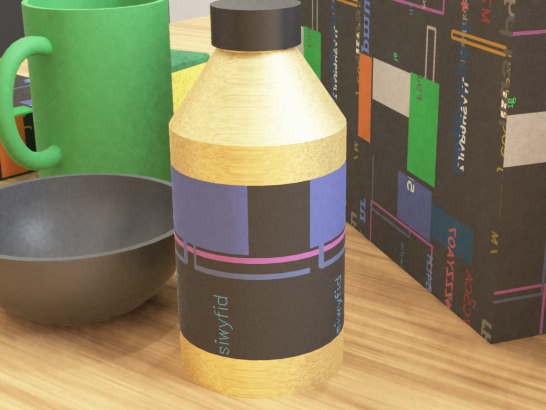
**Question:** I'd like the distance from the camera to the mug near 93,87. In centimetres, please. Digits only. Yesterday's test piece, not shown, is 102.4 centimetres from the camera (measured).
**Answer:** 49.7

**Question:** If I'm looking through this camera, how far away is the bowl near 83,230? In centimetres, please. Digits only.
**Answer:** 43.3

